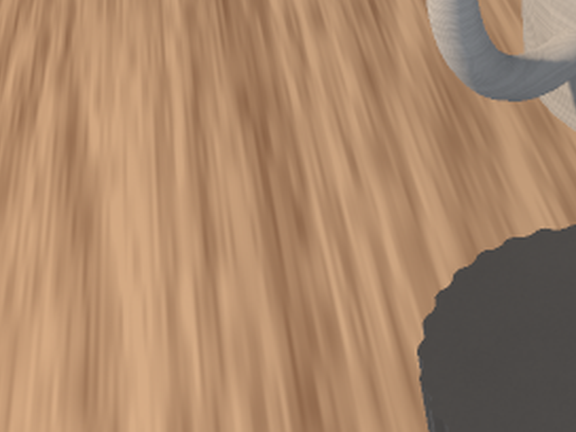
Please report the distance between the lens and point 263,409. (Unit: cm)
19
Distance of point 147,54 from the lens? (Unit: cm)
29
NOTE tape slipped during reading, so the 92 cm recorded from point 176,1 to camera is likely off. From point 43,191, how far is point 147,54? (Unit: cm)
6
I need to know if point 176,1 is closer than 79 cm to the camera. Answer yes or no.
Yes.
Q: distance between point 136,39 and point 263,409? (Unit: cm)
14
